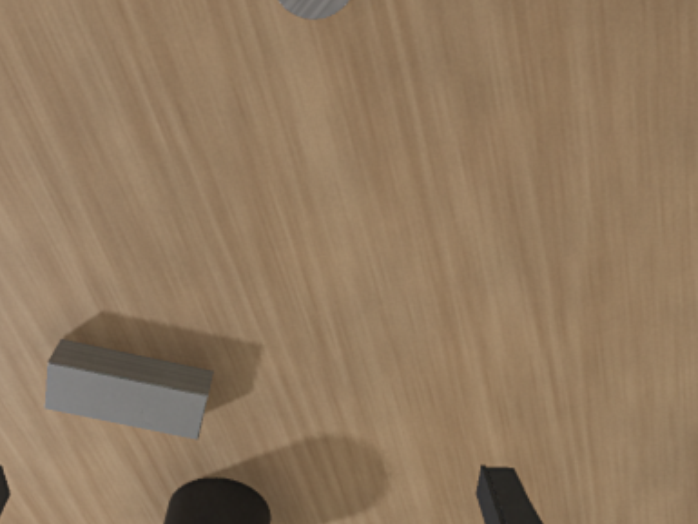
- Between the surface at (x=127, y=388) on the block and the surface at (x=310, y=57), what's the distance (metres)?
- Around 0.125 m
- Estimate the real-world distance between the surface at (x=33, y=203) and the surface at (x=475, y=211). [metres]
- Around 0.138 m
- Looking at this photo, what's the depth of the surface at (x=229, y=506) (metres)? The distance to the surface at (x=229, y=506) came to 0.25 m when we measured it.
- 0.25 m
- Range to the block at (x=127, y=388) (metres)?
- Around 0.22 m
